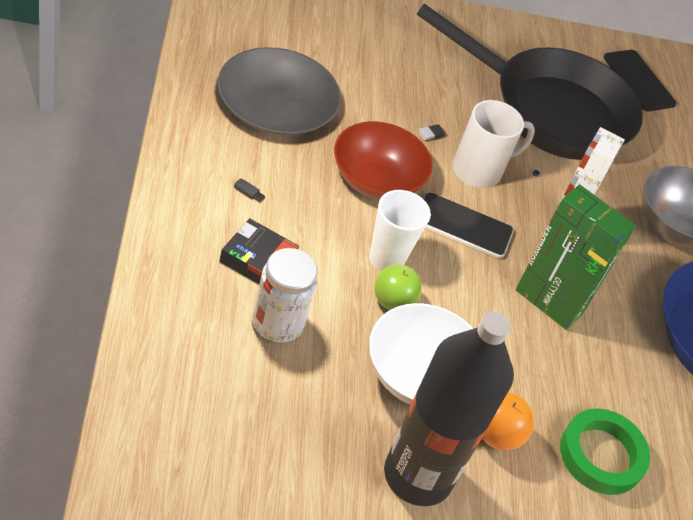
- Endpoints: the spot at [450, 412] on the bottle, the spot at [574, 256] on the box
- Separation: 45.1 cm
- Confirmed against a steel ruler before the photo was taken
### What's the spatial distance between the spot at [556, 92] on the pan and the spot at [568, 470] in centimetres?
Straight line: 84.4 cm.

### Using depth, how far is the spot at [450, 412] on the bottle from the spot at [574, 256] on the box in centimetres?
I get 45.1 cm.

